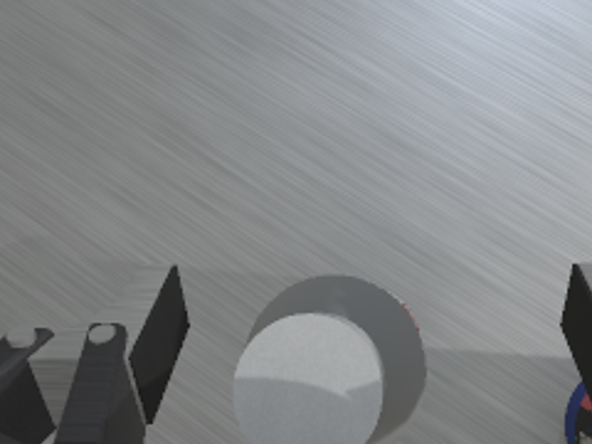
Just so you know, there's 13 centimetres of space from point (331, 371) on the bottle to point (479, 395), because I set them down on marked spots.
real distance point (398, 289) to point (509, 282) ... 4.3 centimetres
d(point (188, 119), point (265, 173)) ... 4.1 centimetres
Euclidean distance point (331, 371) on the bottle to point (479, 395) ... 13 centimetres
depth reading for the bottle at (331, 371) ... 11 centimetres
